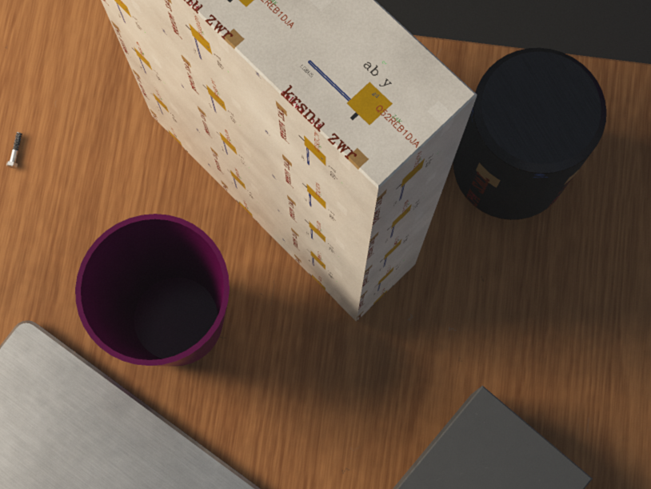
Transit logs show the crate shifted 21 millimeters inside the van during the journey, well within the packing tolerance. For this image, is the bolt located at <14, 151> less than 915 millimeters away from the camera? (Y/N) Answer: Y.
